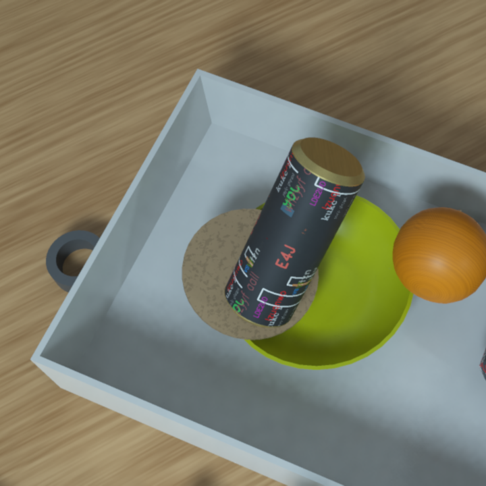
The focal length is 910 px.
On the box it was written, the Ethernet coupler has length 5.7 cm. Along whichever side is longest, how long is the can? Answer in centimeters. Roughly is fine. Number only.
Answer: 14
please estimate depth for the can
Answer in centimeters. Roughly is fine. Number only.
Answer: 60
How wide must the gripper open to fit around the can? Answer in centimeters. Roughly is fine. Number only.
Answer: 5
